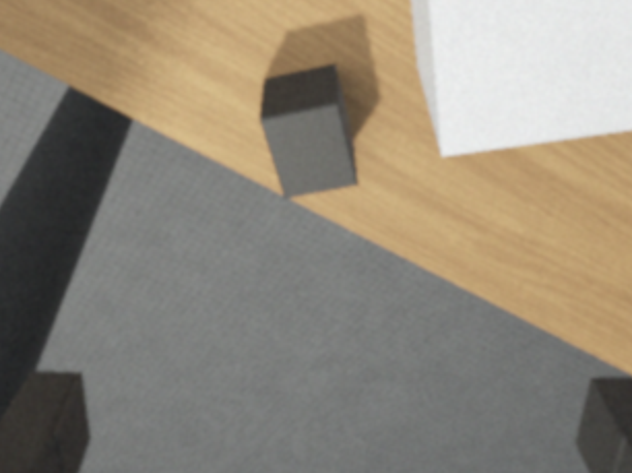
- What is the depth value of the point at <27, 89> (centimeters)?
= 112.3
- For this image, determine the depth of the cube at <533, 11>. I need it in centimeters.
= 17.9
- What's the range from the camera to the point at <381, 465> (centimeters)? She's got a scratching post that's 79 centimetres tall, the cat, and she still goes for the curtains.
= 177.3
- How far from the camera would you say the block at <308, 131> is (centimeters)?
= 23.3
